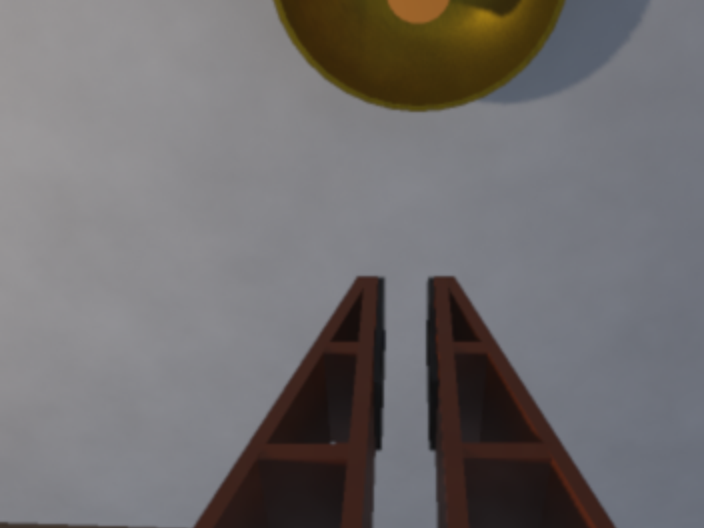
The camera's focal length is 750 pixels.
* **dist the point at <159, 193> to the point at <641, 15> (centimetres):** 25.8
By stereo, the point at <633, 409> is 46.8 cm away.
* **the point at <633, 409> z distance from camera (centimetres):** 46.8
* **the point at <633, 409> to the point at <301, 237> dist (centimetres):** 24.1
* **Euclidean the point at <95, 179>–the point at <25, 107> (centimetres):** 4.6
